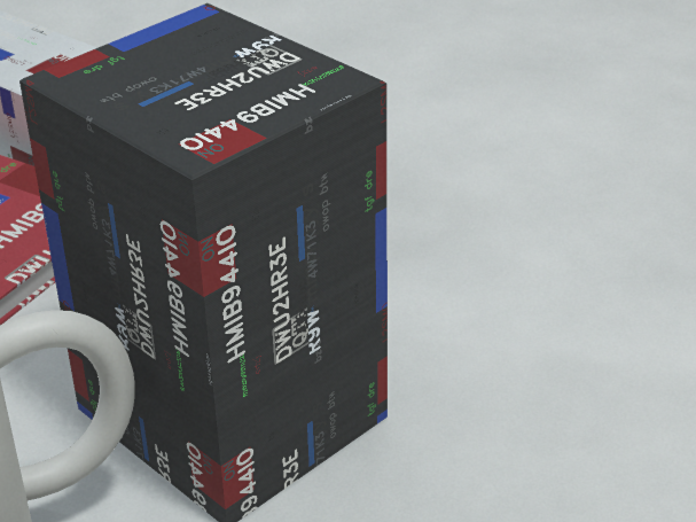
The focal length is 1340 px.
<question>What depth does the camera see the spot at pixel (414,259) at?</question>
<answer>503 millimetres</answer>
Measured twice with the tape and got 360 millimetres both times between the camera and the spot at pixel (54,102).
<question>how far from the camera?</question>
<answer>360 millimetres</answer>
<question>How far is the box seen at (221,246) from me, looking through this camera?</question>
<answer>343 millimetres</answer>
